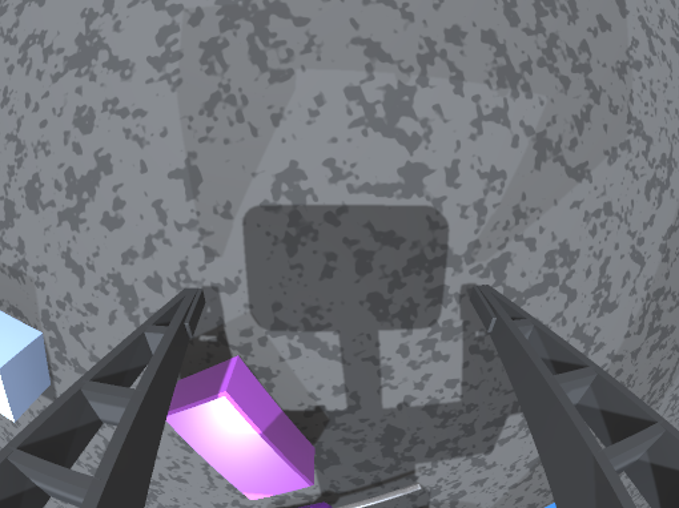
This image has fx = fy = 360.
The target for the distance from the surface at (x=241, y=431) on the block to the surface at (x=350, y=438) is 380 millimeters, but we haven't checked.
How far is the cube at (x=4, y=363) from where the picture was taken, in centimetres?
10.1
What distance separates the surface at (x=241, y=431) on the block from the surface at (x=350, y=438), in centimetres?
5.9
